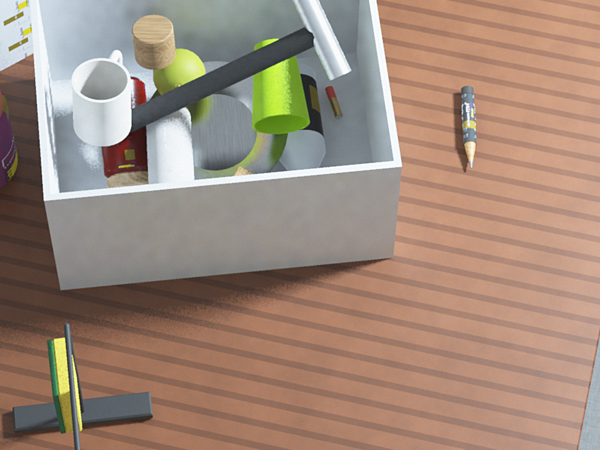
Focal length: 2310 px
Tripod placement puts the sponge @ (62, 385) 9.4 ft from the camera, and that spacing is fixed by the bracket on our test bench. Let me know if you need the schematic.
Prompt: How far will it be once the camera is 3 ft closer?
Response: 6.4 ft

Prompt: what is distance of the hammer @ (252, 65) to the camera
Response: 10.2 ft

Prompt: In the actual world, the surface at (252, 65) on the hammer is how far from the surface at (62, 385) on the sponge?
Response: 1.7 ft

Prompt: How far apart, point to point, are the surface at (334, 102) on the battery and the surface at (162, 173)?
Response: 1.1 ft

